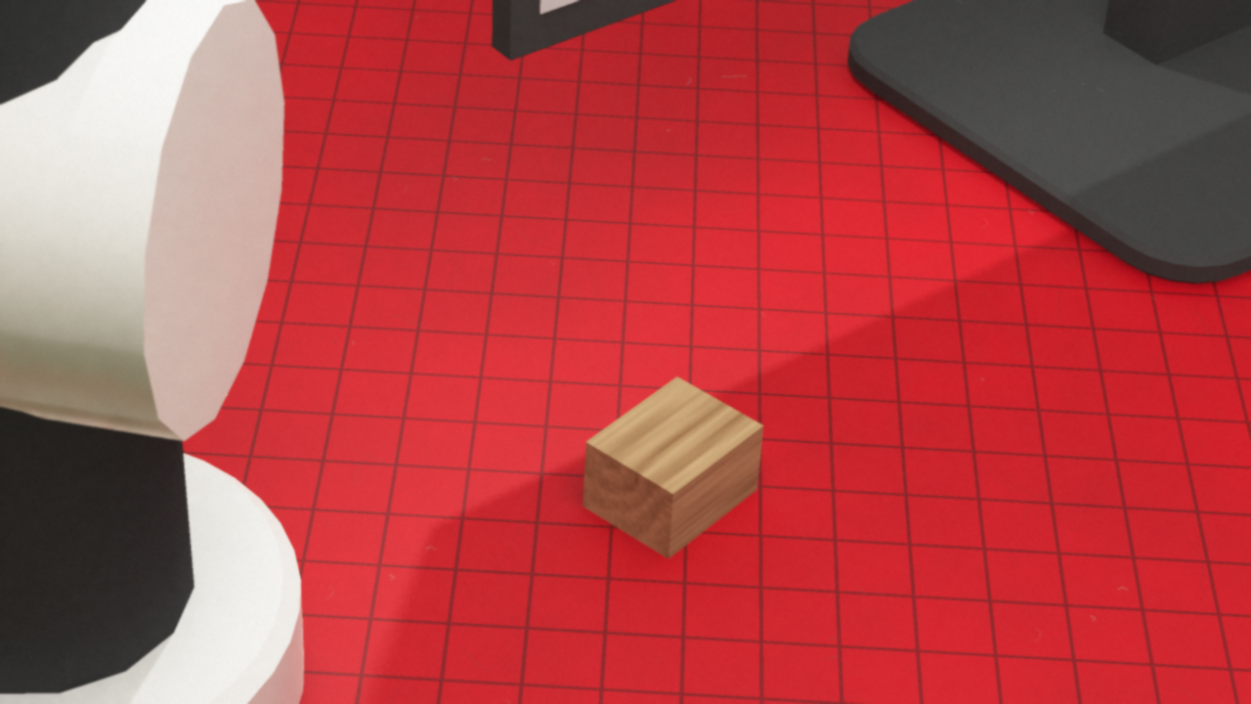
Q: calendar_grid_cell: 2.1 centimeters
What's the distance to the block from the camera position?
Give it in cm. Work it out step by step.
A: Physical span: about 4.6 cm
Endpoints: (603, 519), (739, 412)
Span in the image = sqrt((739 - 603)^2 + (519 - 412)^2) = 173 px
Focal length: about 2540 px
Distance from the camera = focal length * physical span / span in the image = 2540 * 4.6 / 173 = 67.5 cm
